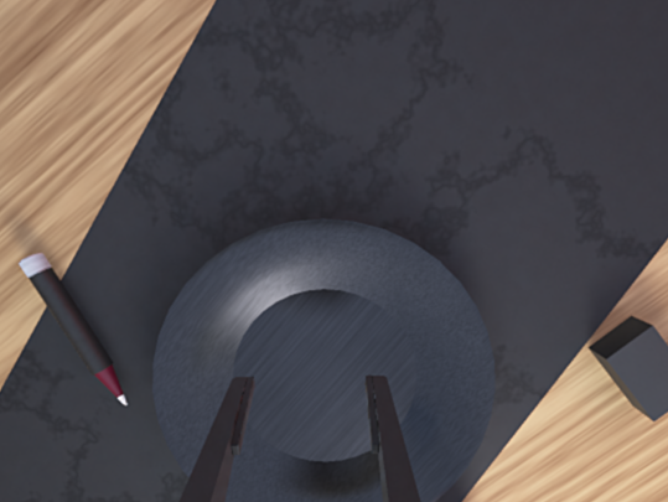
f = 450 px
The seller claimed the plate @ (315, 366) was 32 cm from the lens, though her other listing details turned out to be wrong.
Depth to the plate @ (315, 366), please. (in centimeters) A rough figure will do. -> 28
